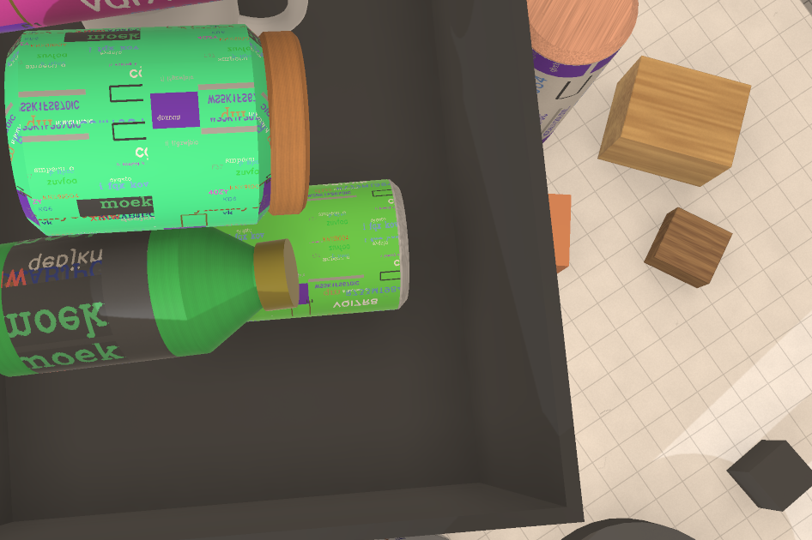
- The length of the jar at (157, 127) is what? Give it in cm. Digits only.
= 10.8
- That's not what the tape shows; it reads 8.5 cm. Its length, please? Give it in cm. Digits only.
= 8.5
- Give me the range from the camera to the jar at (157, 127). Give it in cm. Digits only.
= 26.3
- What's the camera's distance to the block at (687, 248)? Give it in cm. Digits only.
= 38.7
